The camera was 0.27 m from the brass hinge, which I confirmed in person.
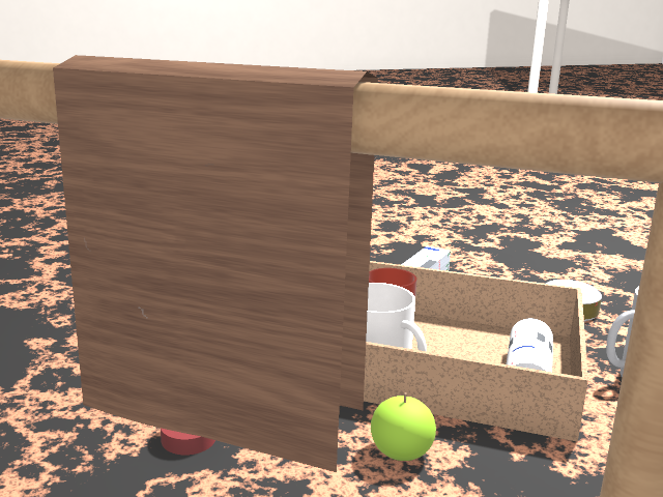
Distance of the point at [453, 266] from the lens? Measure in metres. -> 1.275 metres
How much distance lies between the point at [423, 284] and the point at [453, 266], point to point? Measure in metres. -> 0.229 metres
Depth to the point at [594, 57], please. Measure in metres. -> 4.647 metres
